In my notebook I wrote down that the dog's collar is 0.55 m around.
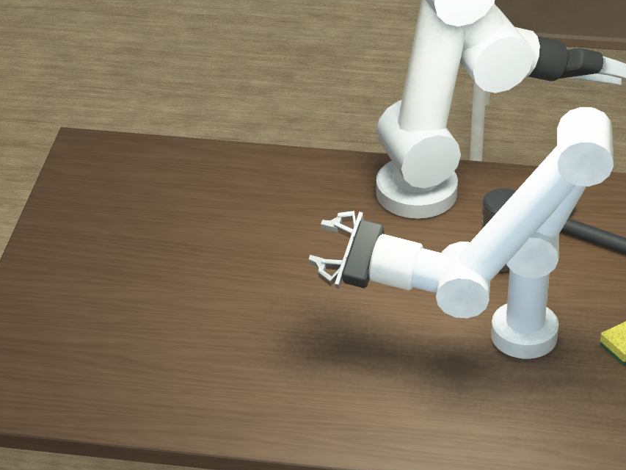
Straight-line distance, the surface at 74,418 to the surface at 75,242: 0.4 m.
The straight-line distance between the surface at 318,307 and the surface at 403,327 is 0.14 m.
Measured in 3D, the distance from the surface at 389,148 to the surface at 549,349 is 0.44 m.
